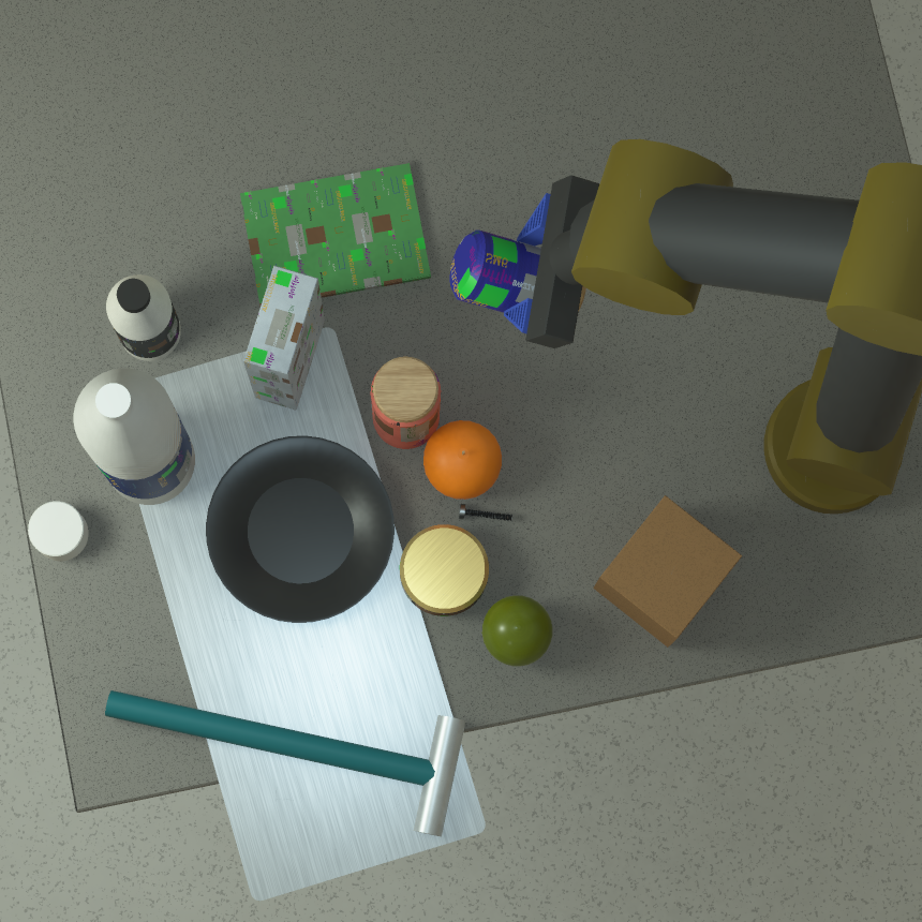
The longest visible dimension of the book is 0.17 meters.
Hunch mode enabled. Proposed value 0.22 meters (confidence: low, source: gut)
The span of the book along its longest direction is 0.17 meters.
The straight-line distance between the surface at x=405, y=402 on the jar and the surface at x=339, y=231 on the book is 0.25 meters.
